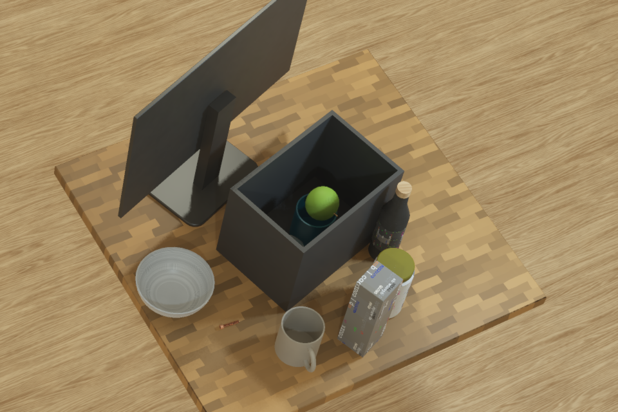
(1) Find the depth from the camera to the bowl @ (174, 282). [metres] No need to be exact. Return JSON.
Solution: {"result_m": 4.2}
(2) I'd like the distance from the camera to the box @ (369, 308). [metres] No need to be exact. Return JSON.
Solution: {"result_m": 4.1}
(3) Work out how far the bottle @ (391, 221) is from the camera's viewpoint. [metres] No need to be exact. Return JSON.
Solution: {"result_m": 4.2}
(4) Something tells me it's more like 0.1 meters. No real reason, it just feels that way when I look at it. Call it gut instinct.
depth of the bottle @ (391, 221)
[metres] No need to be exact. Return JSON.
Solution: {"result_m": 4.2}
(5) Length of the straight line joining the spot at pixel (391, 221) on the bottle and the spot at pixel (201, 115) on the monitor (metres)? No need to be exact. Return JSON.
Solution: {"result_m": 0.4}
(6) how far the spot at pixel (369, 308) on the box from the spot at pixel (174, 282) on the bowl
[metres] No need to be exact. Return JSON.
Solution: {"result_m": 0.4}
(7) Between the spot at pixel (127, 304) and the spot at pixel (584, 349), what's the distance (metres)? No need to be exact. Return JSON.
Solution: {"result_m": 1.1}
